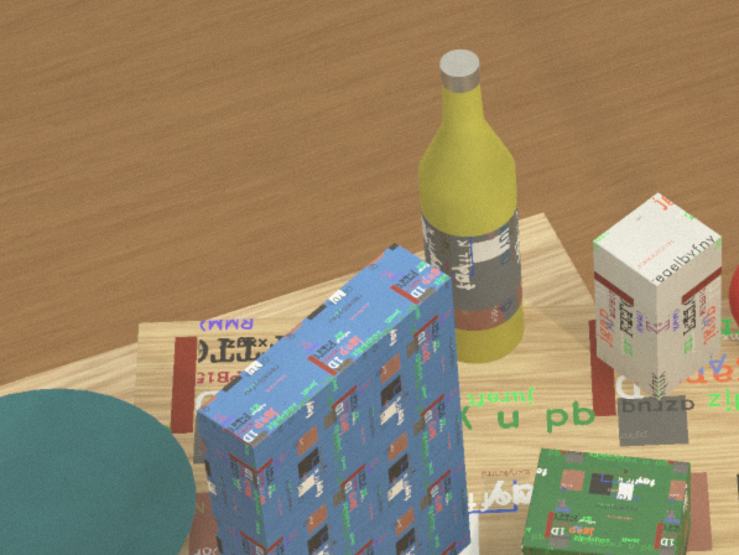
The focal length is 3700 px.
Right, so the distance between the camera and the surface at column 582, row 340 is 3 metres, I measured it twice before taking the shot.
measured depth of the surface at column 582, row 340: 3 metres
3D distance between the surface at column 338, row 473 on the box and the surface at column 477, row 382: 0.35 metres
